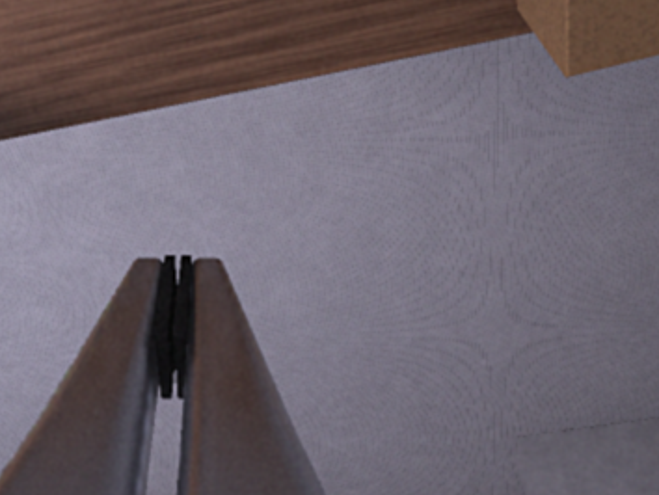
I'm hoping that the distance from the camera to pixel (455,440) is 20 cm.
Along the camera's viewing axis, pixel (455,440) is 207.7 cm out.
